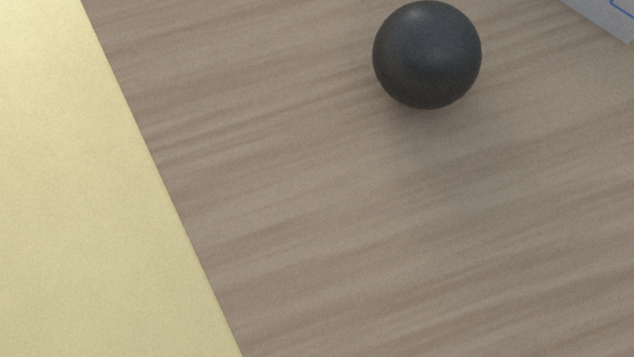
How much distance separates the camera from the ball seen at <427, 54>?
Roughly 433 millimetres

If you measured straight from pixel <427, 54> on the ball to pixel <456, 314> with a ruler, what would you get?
Roughly 90 millimetres

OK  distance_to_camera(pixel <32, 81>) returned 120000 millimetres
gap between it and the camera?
It looks closer to 459 millimetres, so I'd double-check that 120000 millimetres.

